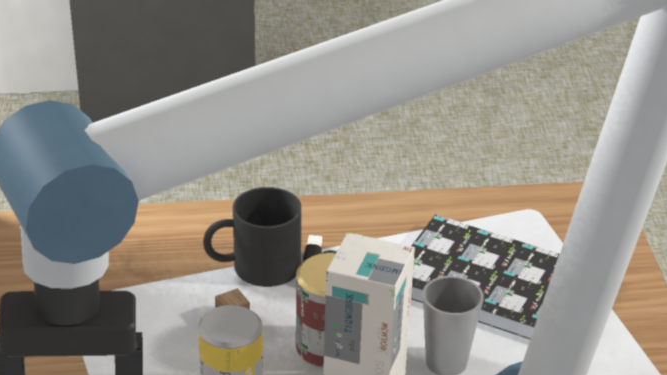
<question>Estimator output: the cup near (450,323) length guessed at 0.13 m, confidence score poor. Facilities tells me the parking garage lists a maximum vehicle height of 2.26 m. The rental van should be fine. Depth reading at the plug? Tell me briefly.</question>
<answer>The z-distance from the camera to the plug is 1.79 m.</answer>
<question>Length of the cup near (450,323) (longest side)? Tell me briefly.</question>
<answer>The longest visible dimension of the cup near (450,323) is 0.11 m.</answer>
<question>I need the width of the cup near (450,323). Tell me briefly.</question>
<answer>In reality, the cup near (450,323) is 0.06 m wide.</answer>
